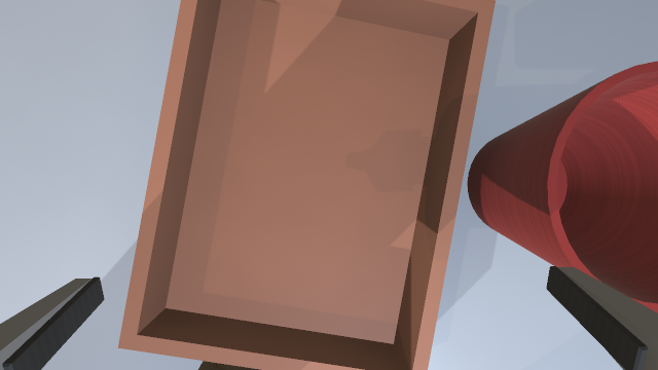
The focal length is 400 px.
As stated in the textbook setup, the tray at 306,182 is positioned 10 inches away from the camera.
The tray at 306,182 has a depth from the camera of 10 inches.
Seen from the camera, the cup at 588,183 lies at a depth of 9.7 inches.
